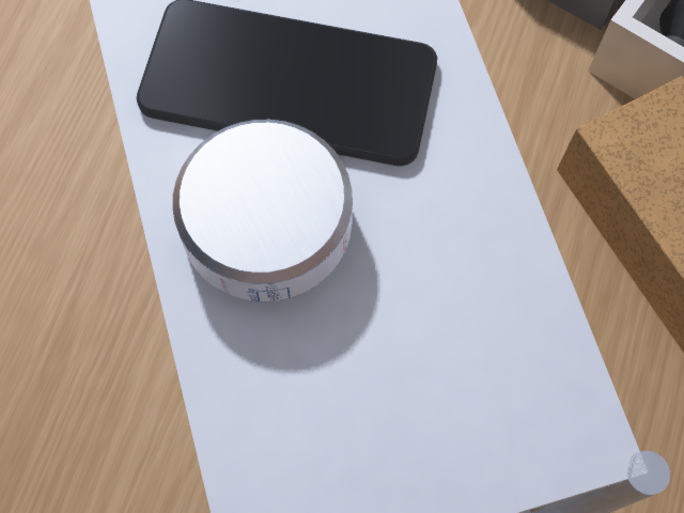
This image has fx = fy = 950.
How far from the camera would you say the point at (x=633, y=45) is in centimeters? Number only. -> 76.7
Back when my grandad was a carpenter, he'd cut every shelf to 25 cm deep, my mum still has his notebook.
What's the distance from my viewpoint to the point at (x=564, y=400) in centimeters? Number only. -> 44.8
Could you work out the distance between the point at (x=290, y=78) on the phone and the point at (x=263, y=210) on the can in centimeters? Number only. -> 9.2
